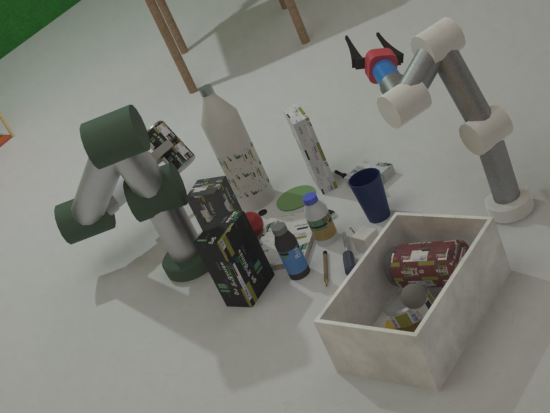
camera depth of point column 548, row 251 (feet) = 6
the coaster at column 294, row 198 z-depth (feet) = 7
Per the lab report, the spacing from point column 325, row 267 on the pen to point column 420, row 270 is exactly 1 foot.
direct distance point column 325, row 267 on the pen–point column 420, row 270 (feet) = 1
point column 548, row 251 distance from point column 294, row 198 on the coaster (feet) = 2
